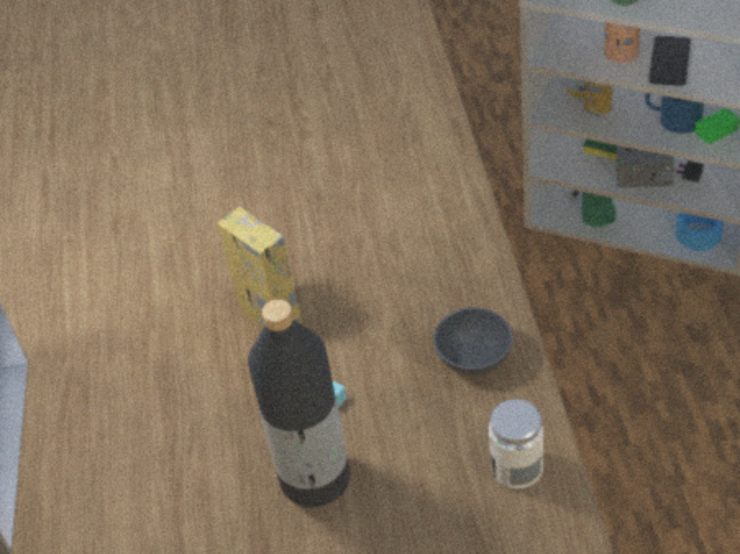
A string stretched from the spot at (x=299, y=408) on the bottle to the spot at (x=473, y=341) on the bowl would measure 0.36 metres.
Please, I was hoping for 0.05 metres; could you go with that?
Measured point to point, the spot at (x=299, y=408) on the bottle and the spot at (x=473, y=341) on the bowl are 0.36 metres apart.
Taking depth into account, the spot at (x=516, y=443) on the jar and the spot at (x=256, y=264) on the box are 0.41 metres apart.
